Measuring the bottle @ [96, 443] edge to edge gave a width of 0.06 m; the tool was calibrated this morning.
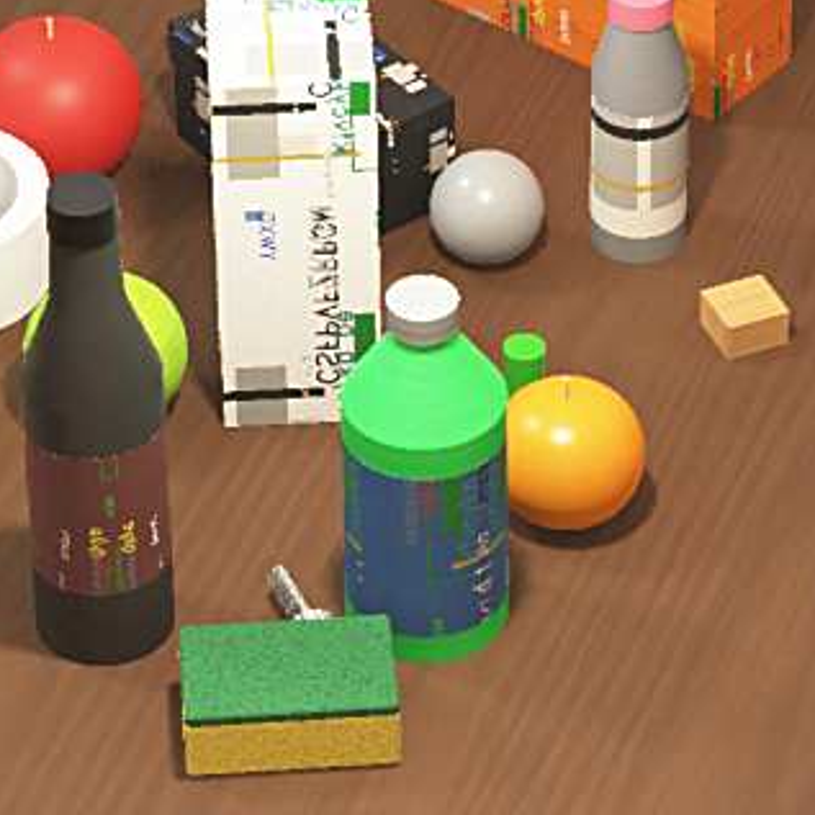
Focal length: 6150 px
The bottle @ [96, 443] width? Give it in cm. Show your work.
Real span = 6.0 cm, as given
No estimate is needed, so the answer is 6.0 cm.
